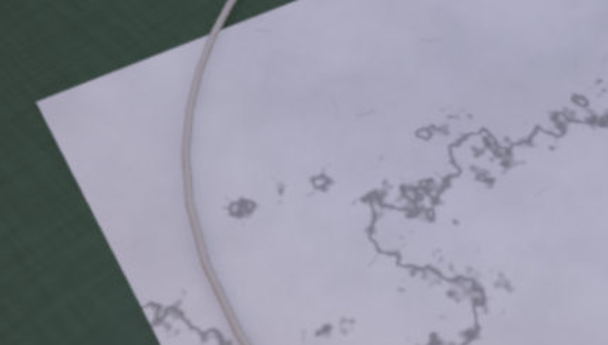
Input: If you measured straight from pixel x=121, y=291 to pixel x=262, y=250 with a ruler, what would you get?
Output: ~5.4 cm
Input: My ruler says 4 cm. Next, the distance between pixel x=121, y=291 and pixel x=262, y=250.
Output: 4 cm
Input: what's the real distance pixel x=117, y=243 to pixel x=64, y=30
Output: ~9.7 cm
